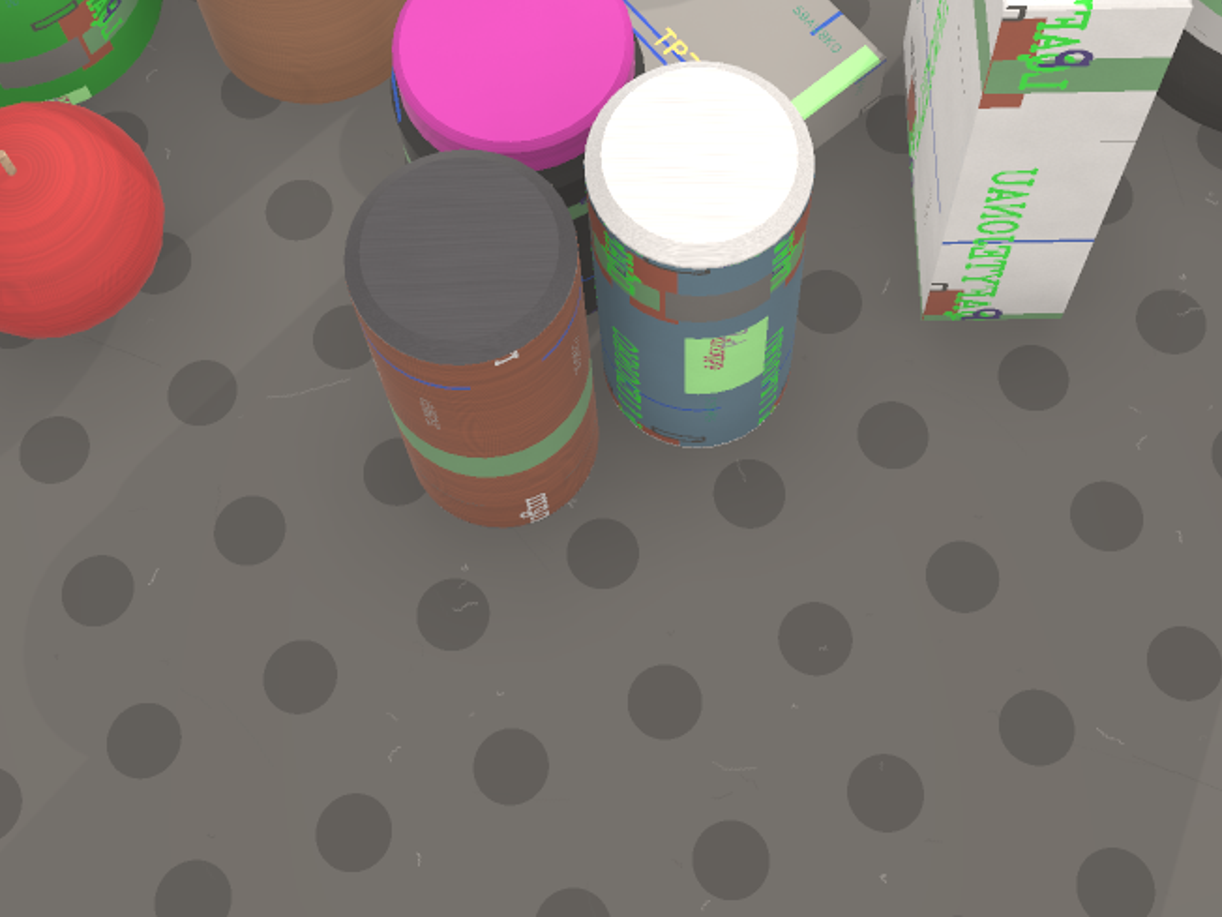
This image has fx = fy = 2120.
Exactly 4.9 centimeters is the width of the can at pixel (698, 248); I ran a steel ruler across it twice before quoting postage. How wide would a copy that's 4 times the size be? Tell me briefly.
That comes to 19.6 centimeters.
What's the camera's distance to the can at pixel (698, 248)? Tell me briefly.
47.2 centimeters.
